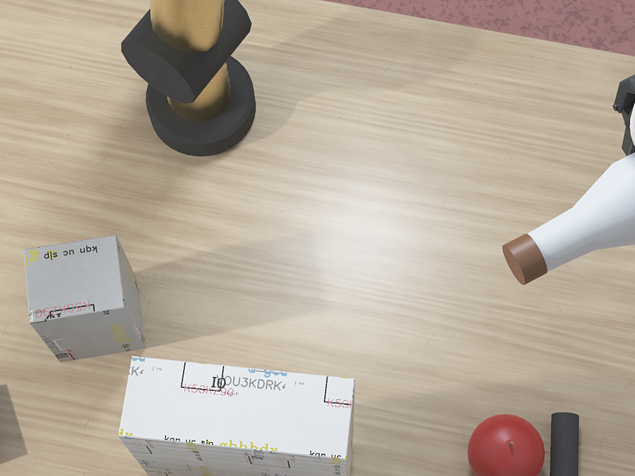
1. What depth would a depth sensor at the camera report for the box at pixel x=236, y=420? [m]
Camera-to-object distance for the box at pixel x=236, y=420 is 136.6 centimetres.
1.366 m.
